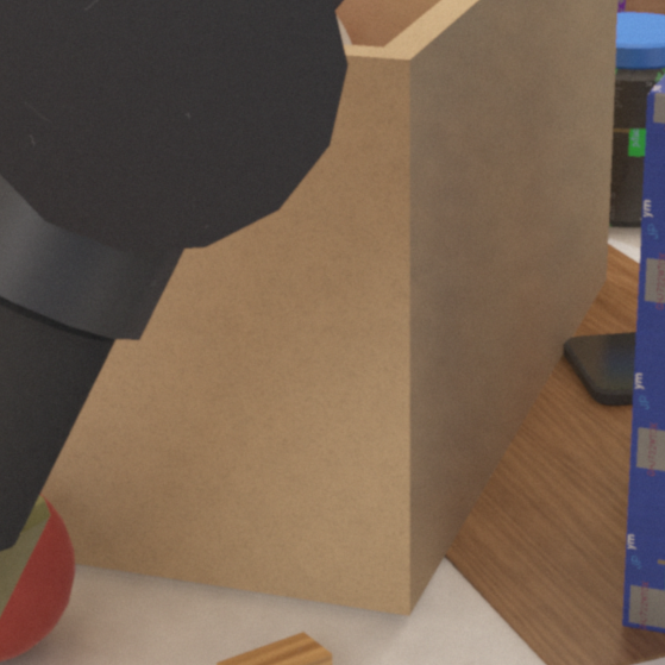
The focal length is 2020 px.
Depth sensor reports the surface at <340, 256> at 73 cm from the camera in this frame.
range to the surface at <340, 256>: 73 cm
